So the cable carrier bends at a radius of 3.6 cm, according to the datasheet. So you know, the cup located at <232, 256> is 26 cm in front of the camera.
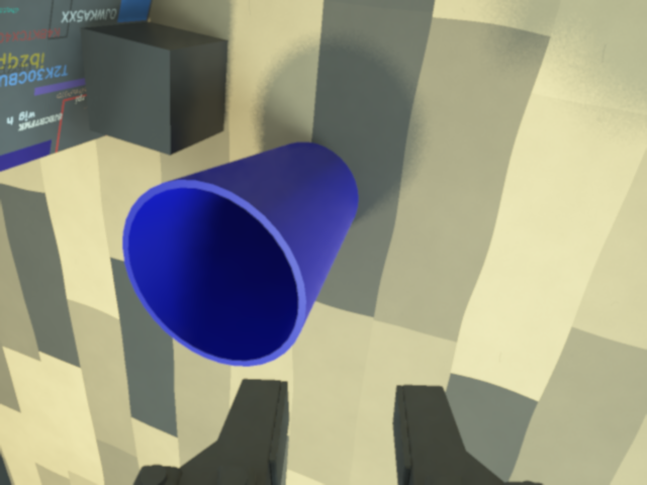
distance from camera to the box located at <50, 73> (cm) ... 23.2
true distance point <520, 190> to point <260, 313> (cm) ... 13.7
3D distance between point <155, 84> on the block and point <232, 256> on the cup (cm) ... 9
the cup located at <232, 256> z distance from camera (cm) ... 26
